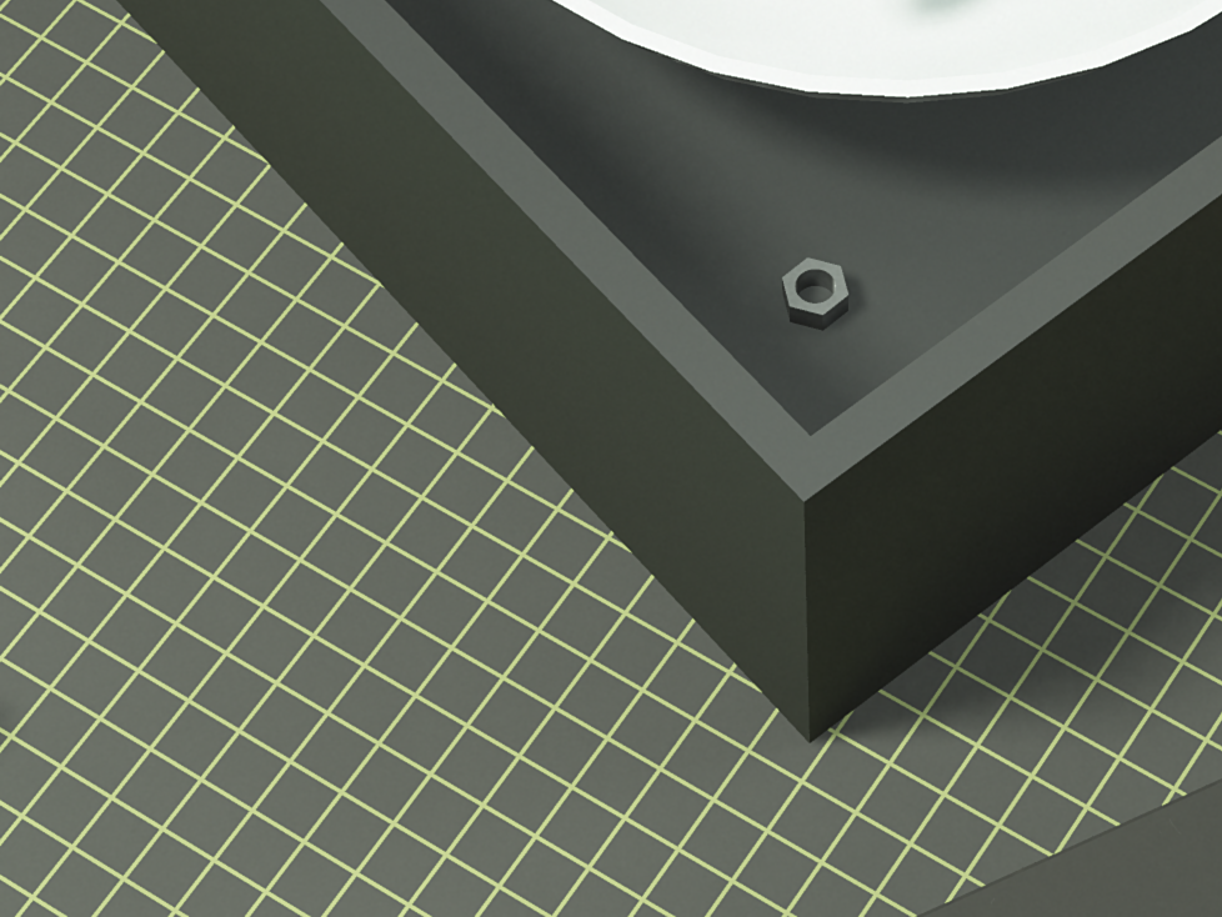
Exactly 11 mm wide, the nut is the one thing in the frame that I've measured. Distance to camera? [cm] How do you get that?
True size ≈ 1.1 cm (your figure)
Endpoints: (784, 302), (845, 286)
Apparent size = sqrt((845 - 784)^2 + (302 - 286)^2) = 63 px
Focal length ≈ 4070 px
Depth = focal length * true size / apparent size = 4070 * 1.1 / 63 = 71.1 cm
